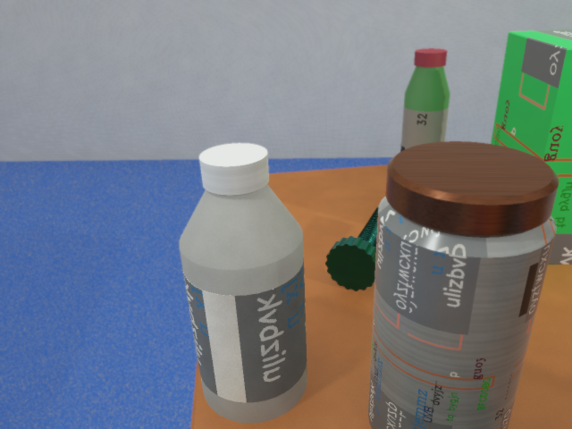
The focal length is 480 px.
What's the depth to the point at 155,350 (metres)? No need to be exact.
1.47 m
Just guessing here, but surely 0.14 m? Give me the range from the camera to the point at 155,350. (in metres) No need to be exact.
1.47 m
